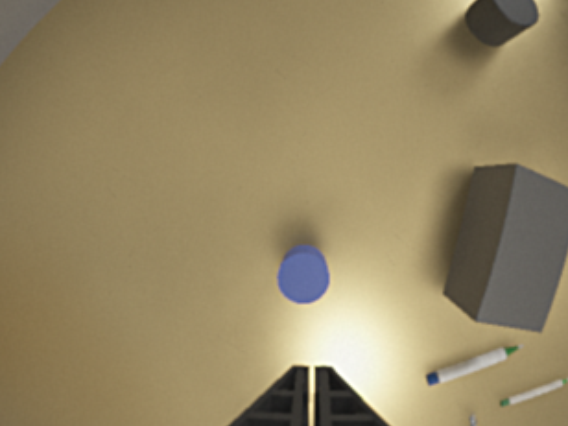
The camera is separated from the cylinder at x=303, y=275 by 0.241 metres.
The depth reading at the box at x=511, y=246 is 0.196 metres.
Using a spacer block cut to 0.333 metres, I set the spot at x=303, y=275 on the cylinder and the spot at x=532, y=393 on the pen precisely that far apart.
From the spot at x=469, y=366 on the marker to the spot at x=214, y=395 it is 0.277 metres.
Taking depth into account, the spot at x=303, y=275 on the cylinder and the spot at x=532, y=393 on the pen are 0.333 metres apart.
